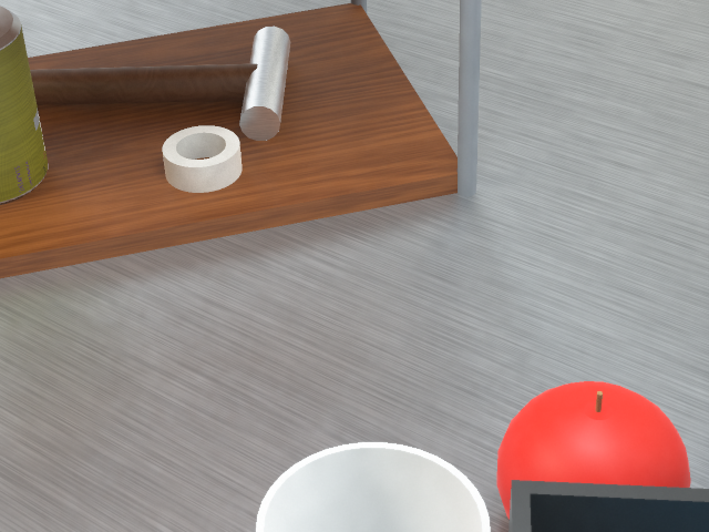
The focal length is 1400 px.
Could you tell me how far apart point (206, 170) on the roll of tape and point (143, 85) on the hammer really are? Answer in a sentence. I get 116 mm.
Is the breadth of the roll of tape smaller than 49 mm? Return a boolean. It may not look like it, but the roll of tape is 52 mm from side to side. false
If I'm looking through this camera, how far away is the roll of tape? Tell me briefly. Depth: 944 mm.
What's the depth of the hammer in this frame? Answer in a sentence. The camera is 1038 mm from the hammer.
